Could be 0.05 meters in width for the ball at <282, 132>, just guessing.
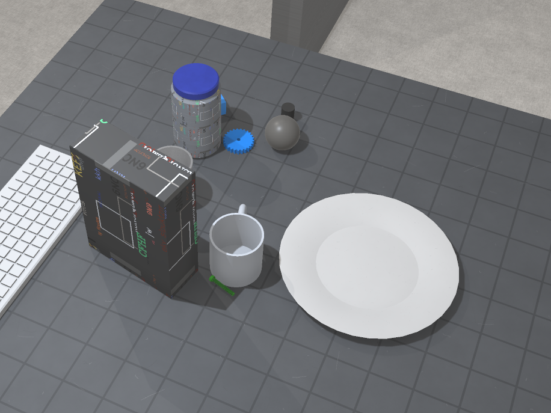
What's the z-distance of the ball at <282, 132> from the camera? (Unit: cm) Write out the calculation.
Actual span ~ 5.4 cm
Edges: (266, 125), (297, 140)
Span in the image = sqrt((297 - 266)**2 + (140 - 125)**2) = 34 px
Focal length ~ 820 px
Distance from the camera = focal length * actual span / span in the image = 820 * 5.4 / 34 = 130.2 cm
